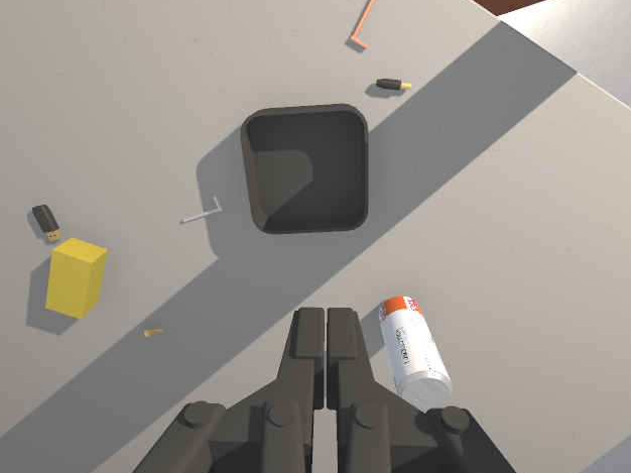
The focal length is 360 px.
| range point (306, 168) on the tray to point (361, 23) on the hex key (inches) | 5.7 |
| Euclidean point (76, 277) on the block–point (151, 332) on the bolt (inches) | 4.6 |
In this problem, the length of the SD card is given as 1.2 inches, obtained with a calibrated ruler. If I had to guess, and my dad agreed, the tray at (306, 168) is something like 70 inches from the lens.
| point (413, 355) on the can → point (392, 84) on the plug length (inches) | 10.5 |
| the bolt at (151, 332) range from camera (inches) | 18.8 |
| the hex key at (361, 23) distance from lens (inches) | 13 |
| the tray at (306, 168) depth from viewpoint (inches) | 15.2 |
